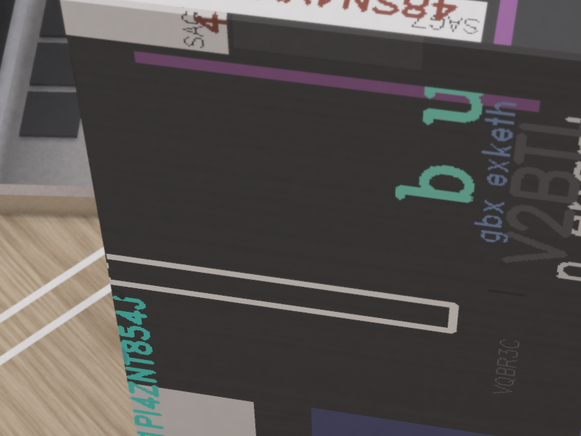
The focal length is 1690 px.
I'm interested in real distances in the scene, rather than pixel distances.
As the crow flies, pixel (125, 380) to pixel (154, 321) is 8.1 centimeters.
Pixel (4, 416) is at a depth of 42 centimeters.
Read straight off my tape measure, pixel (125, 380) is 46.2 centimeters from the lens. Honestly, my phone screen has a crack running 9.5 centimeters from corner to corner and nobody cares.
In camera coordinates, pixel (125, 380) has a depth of 46.2 centimeters.
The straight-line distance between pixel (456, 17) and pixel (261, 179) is 5.7 centimeters.
